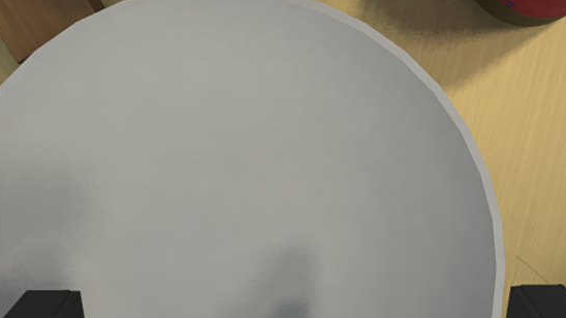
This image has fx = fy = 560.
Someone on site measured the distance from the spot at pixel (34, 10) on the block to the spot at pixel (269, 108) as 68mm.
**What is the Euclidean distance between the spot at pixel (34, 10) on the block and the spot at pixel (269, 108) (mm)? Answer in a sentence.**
It comes to 68mm.

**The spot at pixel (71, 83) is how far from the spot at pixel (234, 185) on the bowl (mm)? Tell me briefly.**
Straight line: 54mm.

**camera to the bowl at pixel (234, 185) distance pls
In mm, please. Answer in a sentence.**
It's 172mm away.

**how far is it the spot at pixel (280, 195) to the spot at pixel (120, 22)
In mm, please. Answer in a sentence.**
I get 67mm.

